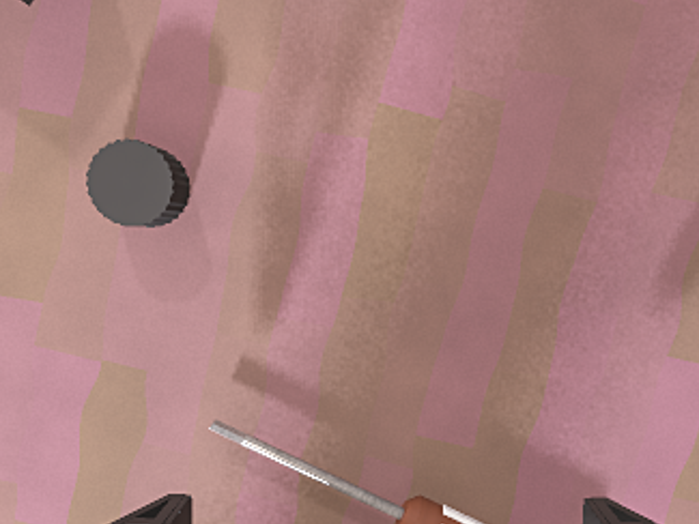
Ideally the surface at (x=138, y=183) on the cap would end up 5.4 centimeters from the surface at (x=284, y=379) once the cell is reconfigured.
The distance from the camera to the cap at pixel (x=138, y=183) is 16.7 centimeters.
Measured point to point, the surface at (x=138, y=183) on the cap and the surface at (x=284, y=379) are 6.7 centimeters apart.
